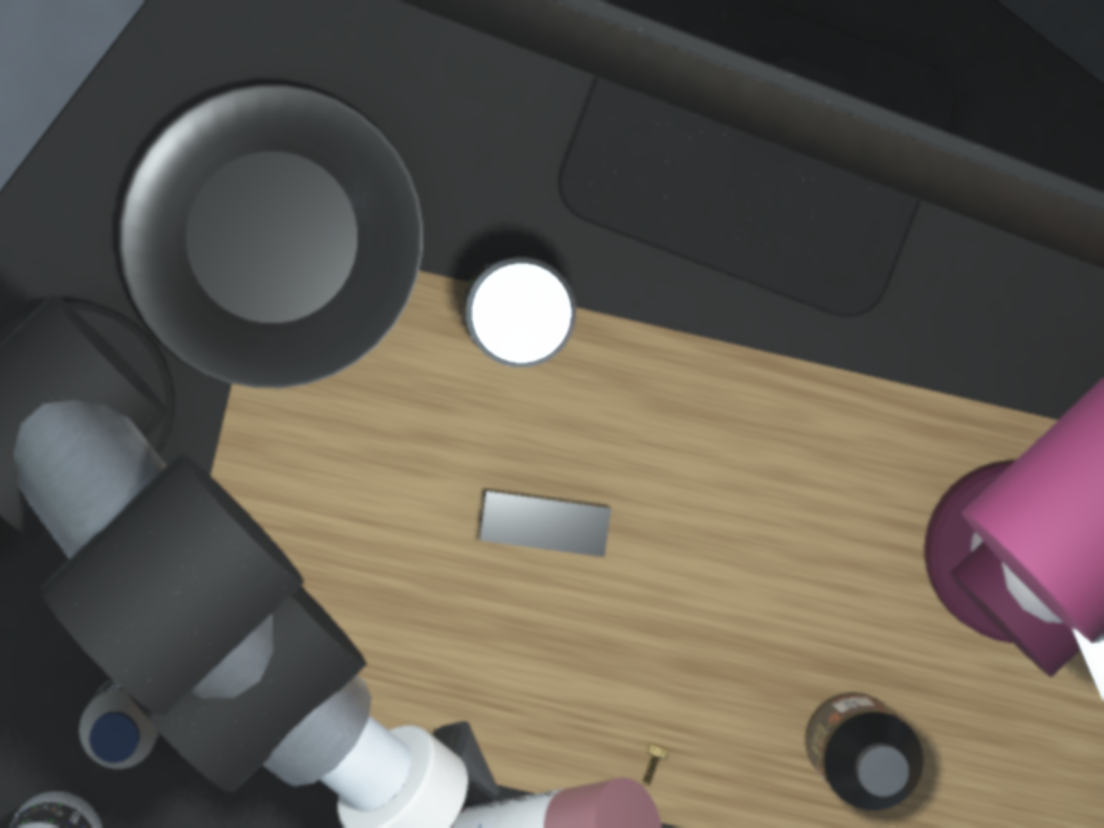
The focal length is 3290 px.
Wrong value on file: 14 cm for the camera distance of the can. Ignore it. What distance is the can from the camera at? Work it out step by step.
Real size ≈ 6.8 cm
Opposite edges: (461, 312), (575, 312)
Size in the image = 575 - 461 = 114 px
Distance from the camera = focal length × real size / size in the image = 3290 × 6.8 / 114 = 196.2 cm
